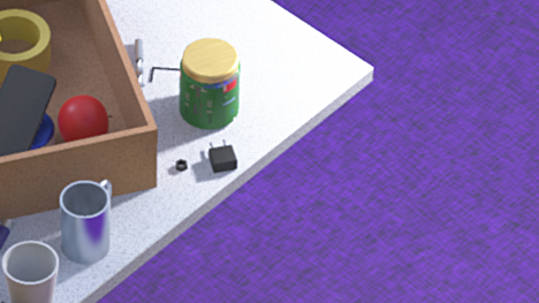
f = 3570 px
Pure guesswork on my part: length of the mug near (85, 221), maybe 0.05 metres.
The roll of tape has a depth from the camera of 5.17 metres.
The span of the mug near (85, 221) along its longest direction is 0.11 metres.
